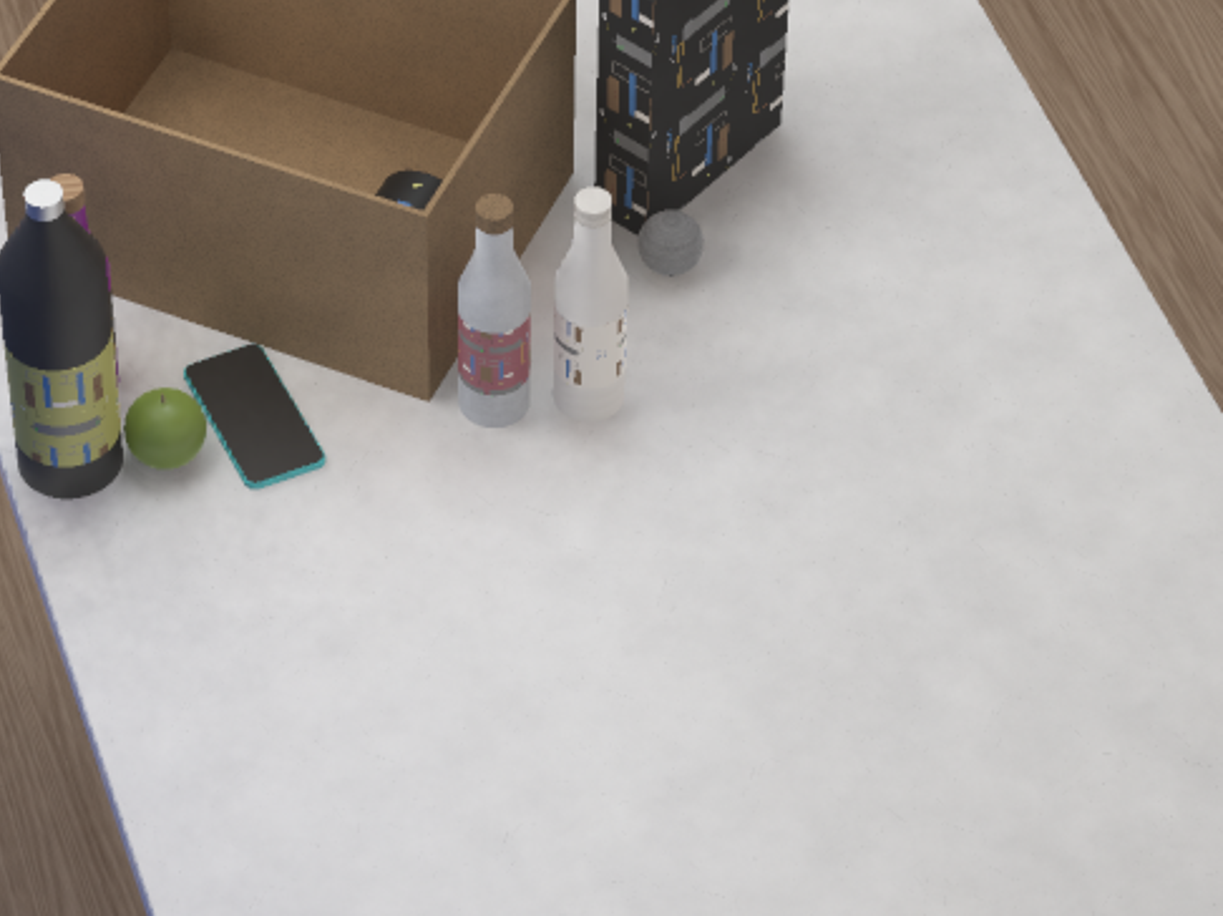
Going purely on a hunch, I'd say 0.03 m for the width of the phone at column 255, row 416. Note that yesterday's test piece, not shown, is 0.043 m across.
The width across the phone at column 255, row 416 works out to 0.07 m.
